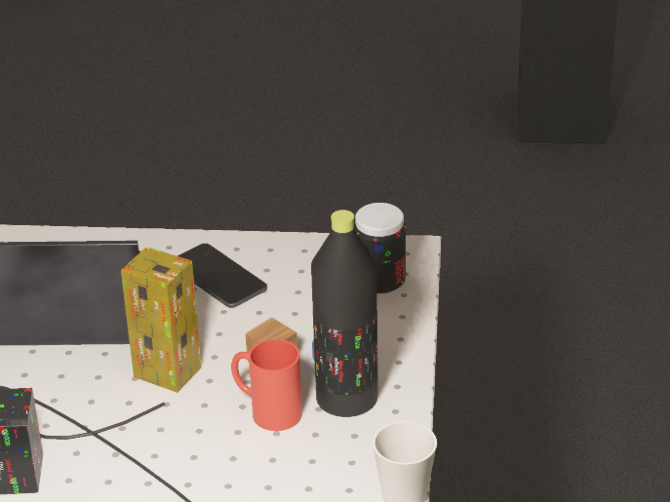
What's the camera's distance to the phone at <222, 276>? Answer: 8.8 feet
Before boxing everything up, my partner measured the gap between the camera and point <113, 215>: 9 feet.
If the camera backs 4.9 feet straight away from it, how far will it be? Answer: 13.9 feet
